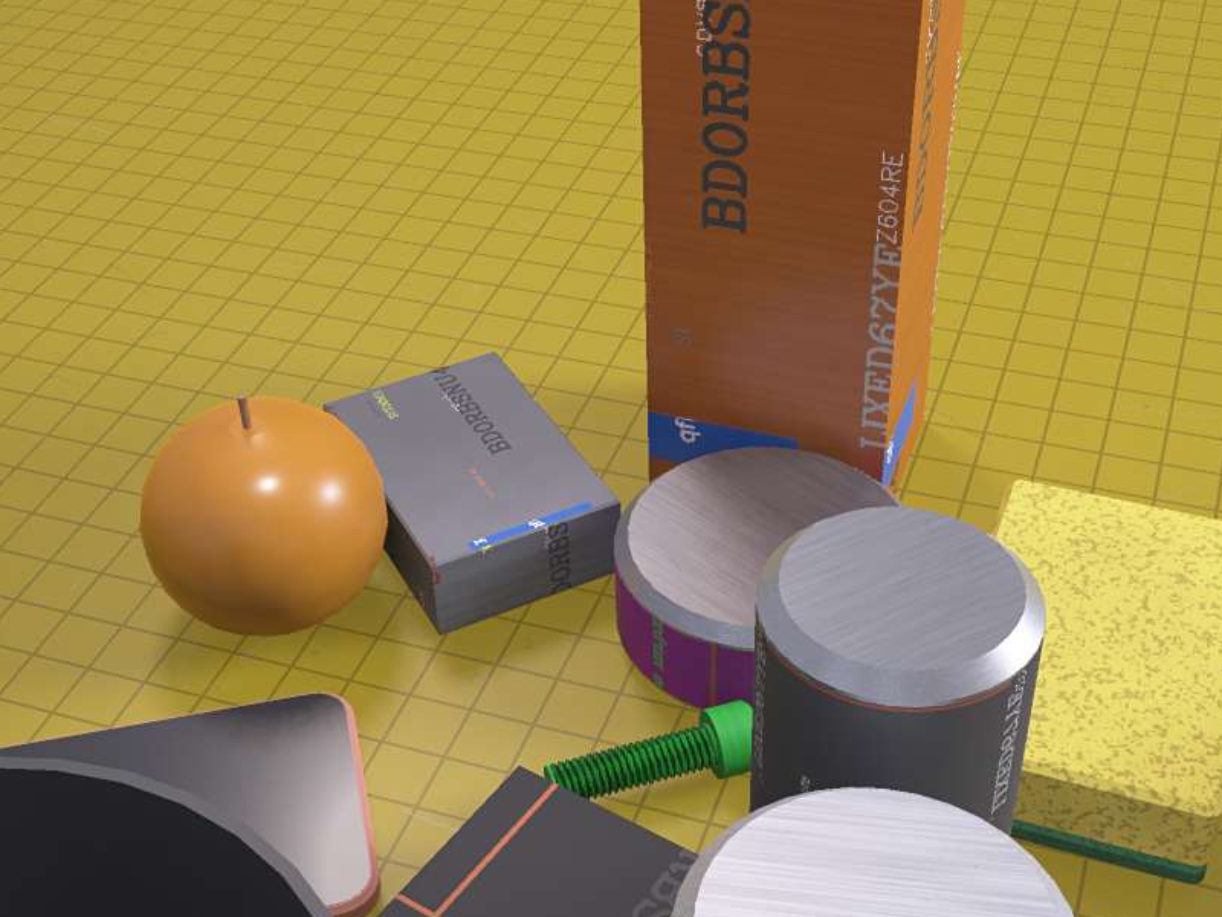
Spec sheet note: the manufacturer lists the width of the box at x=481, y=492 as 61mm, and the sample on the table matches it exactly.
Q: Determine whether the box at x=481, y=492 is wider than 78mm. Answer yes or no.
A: No.
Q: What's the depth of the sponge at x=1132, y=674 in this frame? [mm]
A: 460
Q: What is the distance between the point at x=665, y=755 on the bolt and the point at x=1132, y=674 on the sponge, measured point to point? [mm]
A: 121
